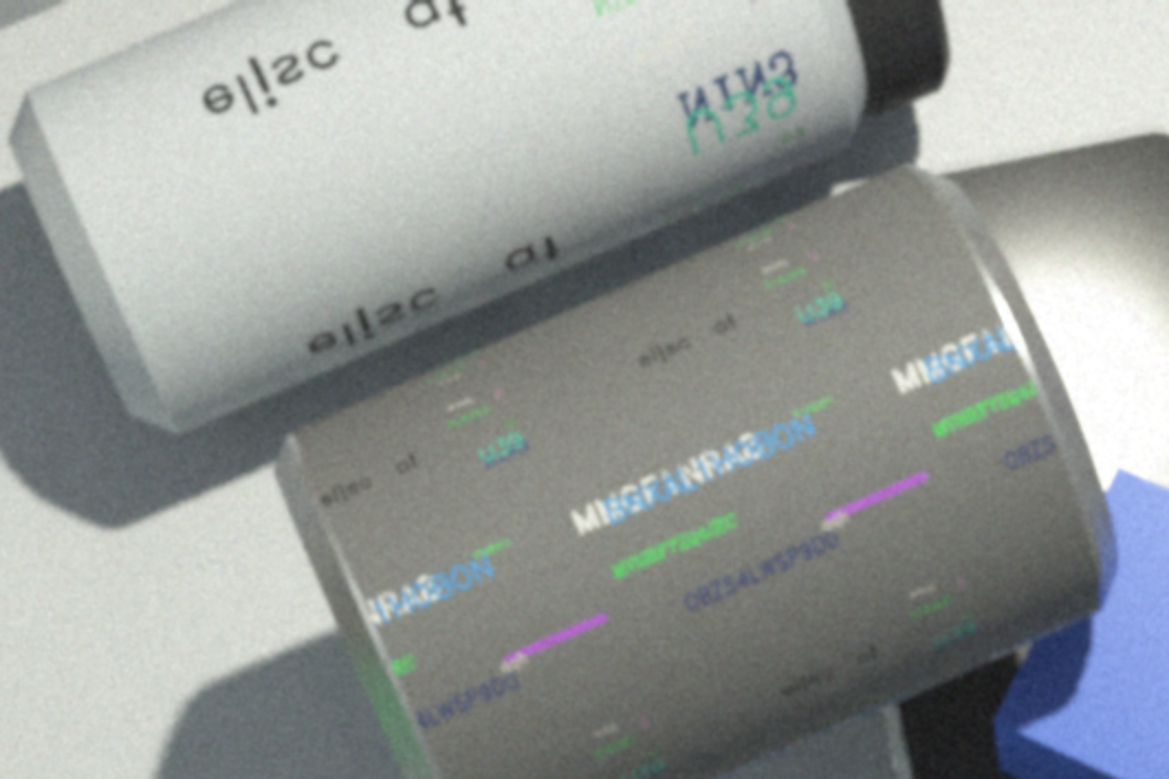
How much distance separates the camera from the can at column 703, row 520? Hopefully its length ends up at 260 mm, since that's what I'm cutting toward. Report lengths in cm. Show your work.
True size ≈ 10.9 cm
Edge pixels: (357, 672), (1056, 362)
Size in the image = √((1056 − 357)² + (672 − 362)²) = 765 px
Focal length ≈ 4070 px
Depth = focal length × true size / size in the image = 4070 × 10.9 / 765 = 58.0 cm
